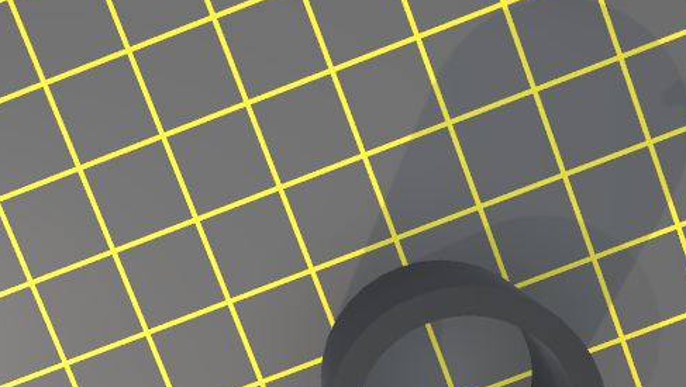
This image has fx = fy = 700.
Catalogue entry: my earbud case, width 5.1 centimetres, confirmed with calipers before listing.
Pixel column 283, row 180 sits 28 centimetres from the camera.
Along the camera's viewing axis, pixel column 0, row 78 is 27 centimetres out.
